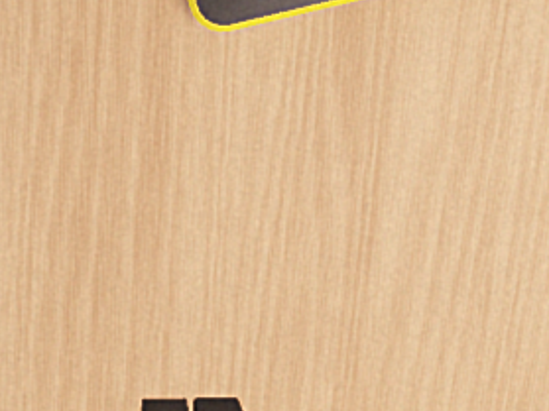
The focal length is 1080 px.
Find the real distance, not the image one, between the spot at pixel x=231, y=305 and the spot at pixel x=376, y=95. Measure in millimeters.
79 mm
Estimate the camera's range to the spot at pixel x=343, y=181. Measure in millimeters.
333 mm
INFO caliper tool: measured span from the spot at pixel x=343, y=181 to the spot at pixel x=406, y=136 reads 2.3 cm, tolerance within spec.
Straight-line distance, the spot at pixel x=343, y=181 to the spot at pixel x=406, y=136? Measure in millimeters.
23 mm
